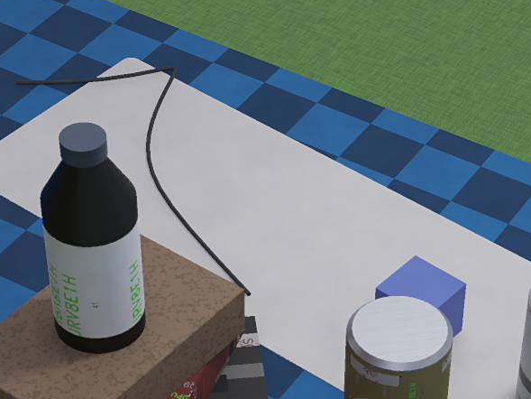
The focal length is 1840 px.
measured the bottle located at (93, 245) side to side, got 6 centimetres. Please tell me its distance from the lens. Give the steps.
Real size: about 6.0 cm (as stated)
Endpoints: (45, 243), (139, 232)
Size in the image = sqrt((139 - 45)^2 + (243 - 232)^2) = 95 px
Depth = focal length * real size / size in the image = 1840 * 6.0 / 95 = 116.2 cm
